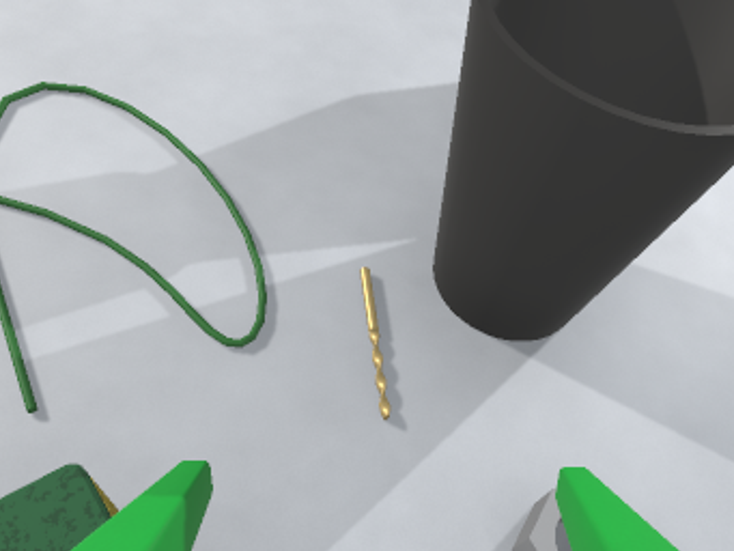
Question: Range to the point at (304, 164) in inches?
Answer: 10.9

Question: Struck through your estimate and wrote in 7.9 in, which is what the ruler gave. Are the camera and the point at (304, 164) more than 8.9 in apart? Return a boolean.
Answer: false

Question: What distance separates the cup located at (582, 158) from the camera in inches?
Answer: 4.2

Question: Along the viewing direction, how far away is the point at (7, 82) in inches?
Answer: 8.1

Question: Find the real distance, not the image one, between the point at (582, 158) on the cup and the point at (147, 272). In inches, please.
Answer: 4.5

